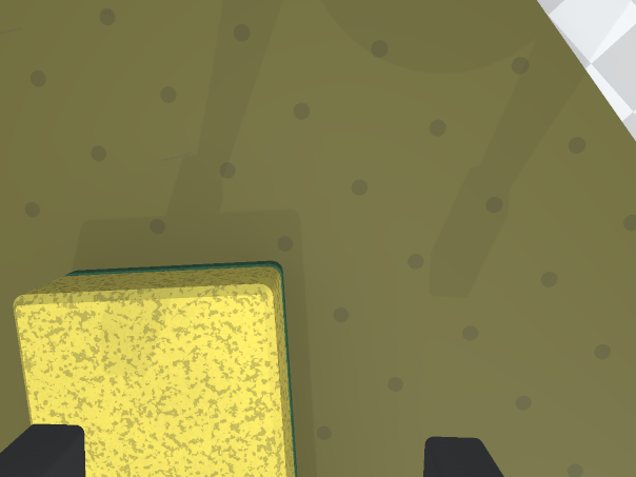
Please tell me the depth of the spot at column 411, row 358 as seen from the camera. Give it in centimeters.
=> 13.9
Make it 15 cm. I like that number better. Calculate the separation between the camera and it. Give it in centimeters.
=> 13.9
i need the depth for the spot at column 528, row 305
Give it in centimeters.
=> 13.6
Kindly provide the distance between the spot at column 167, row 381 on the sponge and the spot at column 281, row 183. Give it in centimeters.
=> 5.8
